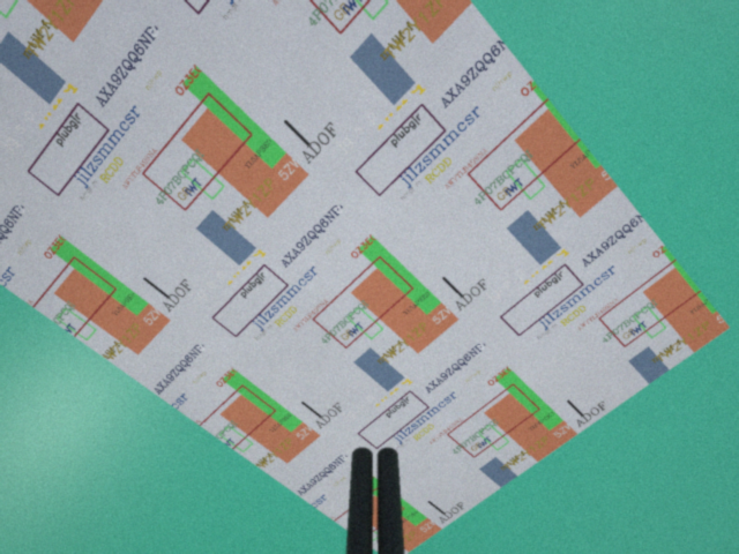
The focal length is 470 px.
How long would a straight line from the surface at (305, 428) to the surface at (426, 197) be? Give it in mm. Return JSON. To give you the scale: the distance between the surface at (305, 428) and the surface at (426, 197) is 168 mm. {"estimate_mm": 168}
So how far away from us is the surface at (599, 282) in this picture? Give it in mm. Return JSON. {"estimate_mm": 269}
